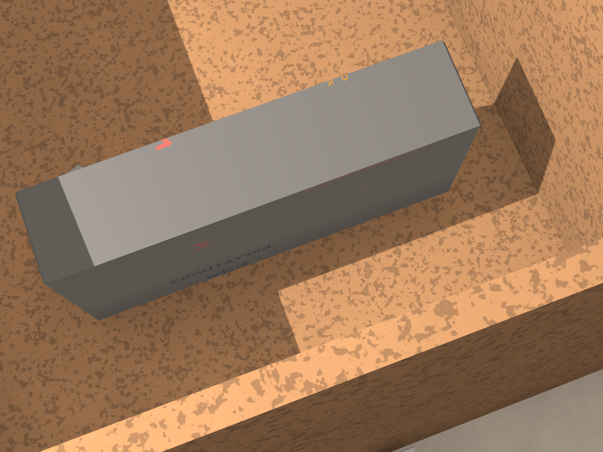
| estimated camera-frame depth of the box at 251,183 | 14.5 inches |
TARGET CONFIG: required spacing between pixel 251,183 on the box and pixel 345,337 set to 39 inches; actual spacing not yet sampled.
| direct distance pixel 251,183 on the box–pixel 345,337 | 6.2 inches |
